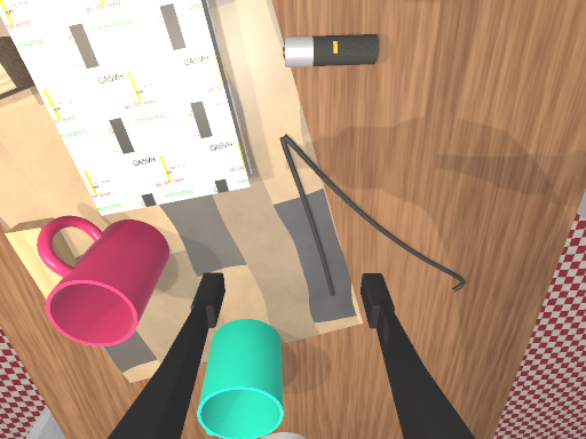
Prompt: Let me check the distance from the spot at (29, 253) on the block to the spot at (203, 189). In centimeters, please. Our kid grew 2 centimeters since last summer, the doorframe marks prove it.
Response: As the crow flies, the spot at (29, 253) on the block to the spot at (203, 189) is 18.4 centimeters.

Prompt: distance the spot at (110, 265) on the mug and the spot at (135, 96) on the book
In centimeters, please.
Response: Measured in 3D, the distance from the spot at (110, 265) on the mug to the spot at (135, 96) on the book is 13.1 centimeters.

